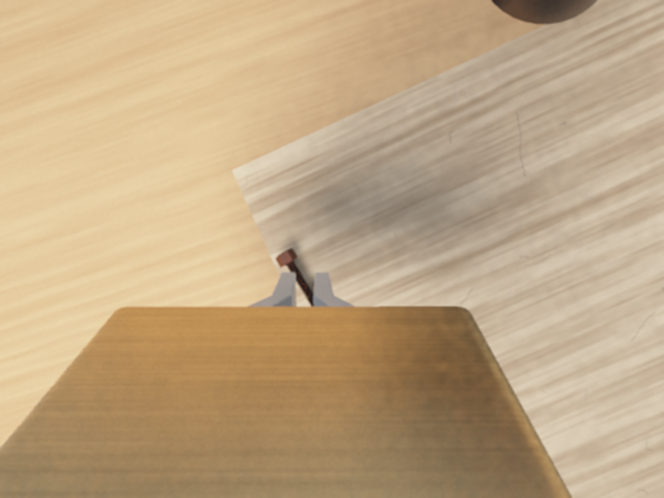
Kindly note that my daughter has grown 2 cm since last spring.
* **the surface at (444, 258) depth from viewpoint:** 22.8 cm.
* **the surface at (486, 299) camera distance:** 22.7 cm.
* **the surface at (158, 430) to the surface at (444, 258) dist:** 17.9 cm.
